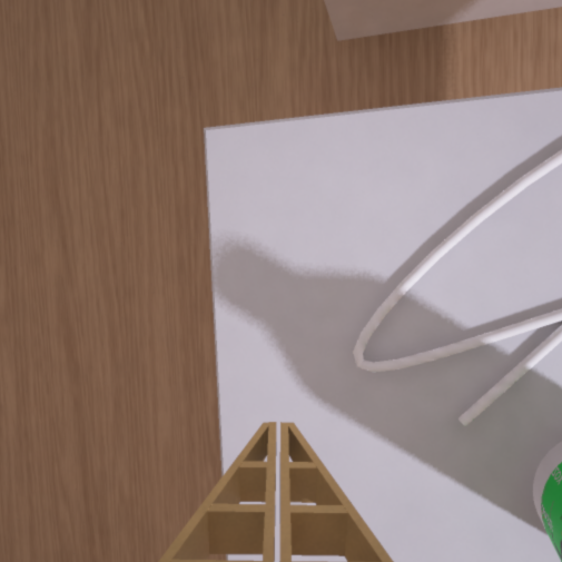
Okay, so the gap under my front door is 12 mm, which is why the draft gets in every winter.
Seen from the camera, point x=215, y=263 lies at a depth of 269 mm.
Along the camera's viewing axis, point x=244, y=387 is 271 mm out.
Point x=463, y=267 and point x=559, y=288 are 44 mm apart.
